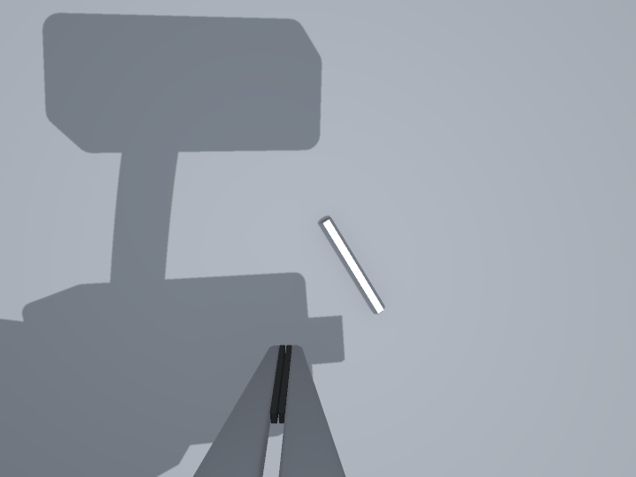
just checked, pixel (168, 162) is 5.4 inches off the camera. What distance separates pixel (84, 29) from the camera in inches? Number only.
5.1

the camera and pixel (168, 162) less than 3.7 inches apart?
nope

